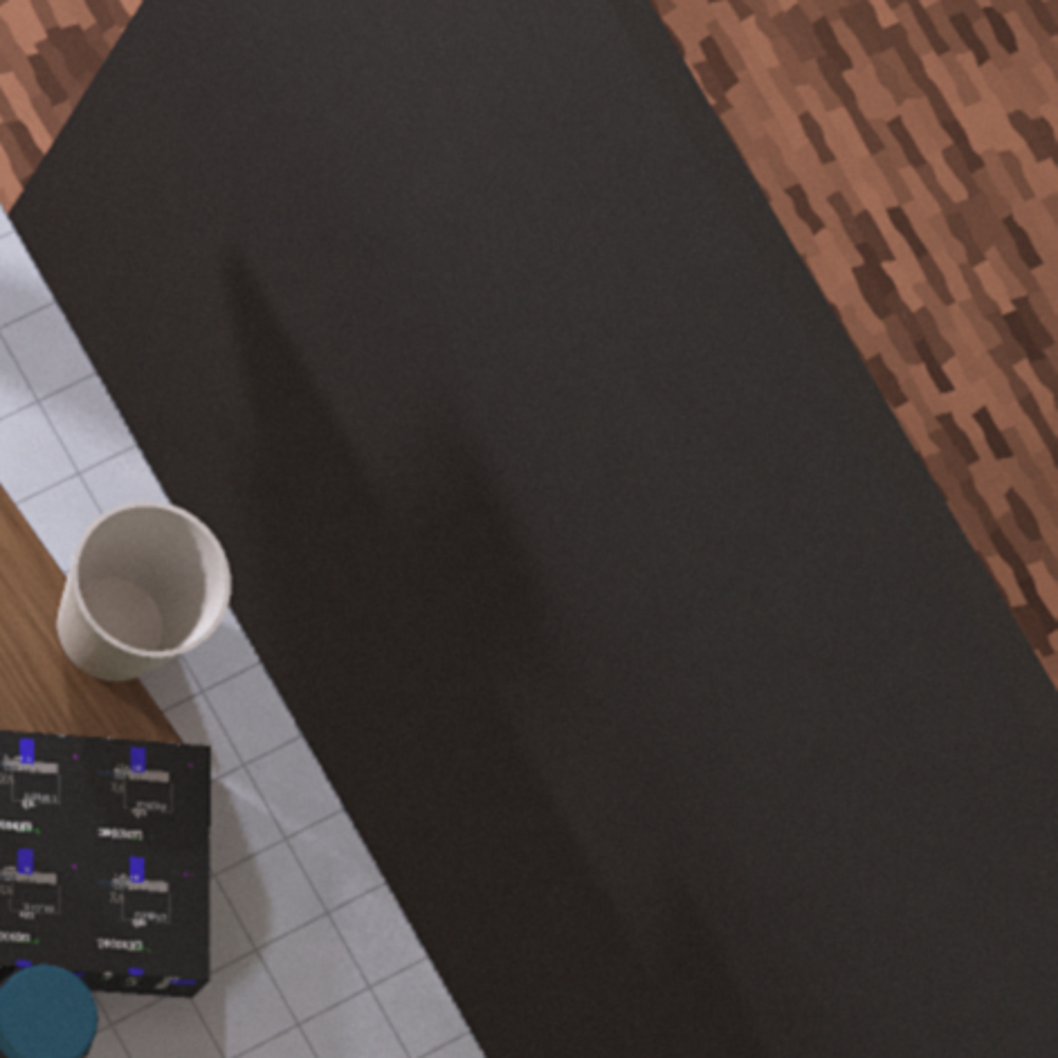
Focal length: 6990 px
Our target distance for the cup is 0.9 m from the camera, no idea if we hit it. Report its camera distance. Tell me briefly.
The camera is 3.87 m from the cup.
